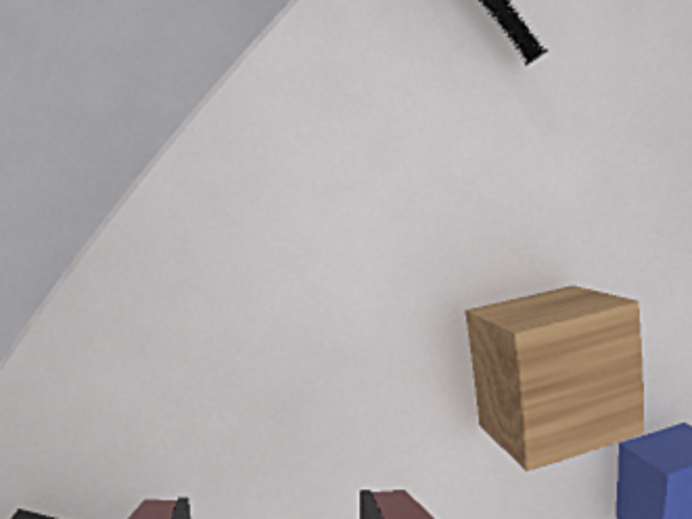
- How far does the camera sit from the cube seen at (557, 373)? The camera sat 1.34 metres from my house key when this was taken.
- 0.126 metres
